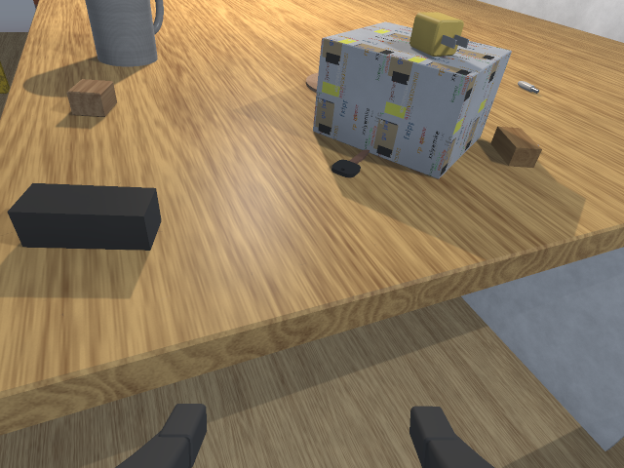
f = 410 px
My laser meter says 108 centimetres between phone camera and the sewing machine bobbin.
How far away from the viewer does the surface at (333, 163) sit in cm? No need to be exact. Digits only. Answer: 36
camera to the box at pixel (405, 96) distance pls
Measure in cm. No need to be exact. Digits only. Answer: 34
